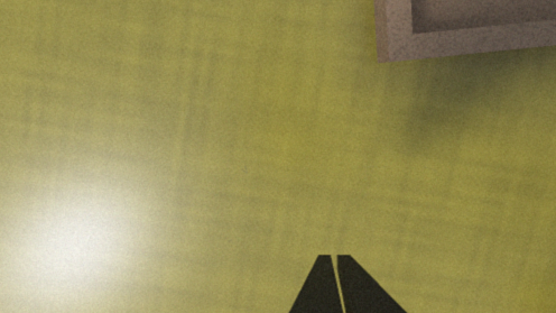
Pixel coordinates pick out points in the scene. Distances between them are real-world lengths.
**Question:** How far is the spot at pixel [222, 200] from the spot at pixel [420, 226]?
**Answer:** roughly 7.6 cm

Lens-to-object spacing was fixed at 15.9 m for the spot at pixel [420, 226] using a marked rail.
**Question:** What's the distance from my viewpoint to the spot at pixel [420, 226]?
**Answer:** Roughly 15.9 cm. The 15.9 m figure must have the wrong number or unit.

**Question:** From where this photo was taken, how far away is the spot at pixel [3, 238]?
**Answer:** roughly 15.9 cm

